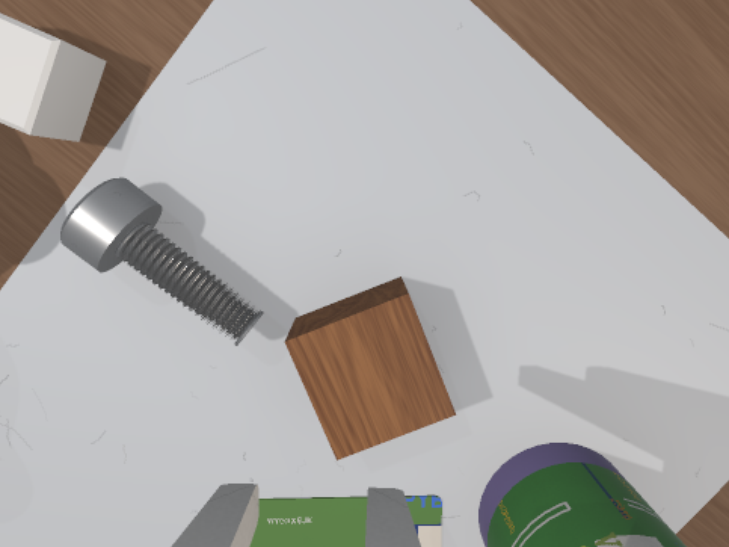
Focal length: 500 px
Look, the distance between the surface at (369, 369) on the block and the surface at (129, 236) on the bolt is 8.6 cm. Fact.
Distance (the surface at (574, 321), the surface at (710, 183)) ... 6.9 cm
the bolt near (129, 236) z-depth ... 15.7 cm
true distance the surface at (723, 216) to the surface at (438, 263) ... 10.6 cm
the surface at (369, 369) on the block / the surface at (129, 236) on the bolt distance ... 8.6 cm
